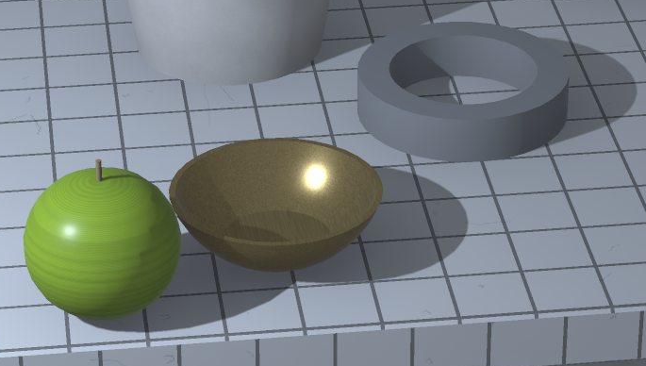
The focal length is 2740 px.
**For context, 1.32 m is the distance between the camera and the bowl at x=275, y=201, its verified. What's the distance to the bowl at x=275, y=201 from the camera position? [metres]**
1.32

